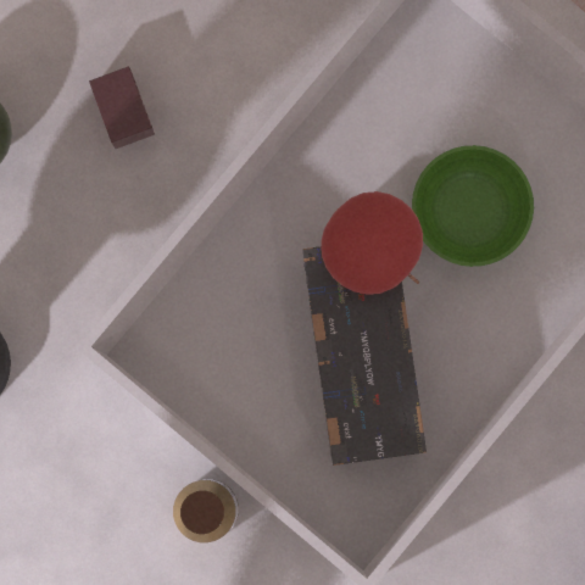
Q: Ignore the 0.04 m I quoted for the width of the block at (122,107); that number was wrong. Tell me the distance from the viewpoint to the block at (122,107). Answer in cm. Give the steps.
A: Physical size ≈ 3.2 cm
Edges: (101, 115), (142, 100)
Size in pixels = √((142 - 101)² + (115 - 100)²) = 44 px
Focal length ≈ 2230 px
Distance = focal length · physical size / size in pixels = 2230 · 3.2 / 44 = 162.2 cm
